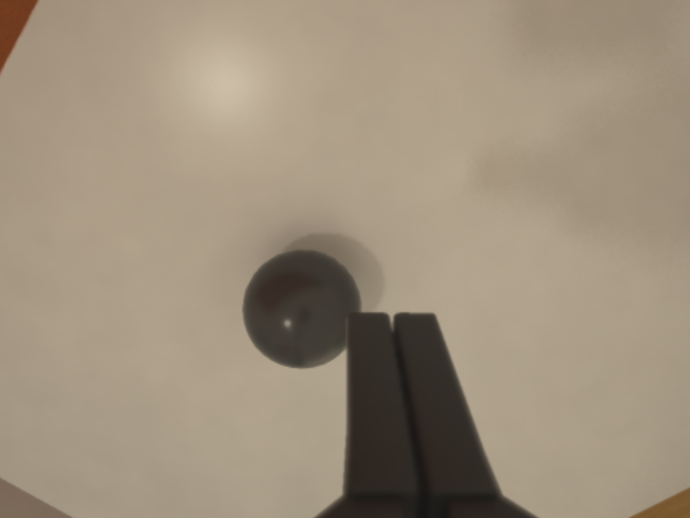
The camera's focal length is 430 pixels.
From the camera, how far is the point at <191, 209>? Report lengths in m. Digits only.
0.258
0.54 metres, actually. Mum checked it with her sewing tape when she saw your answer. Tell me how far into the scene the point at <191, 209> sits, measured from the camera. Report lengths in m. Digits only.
0.54
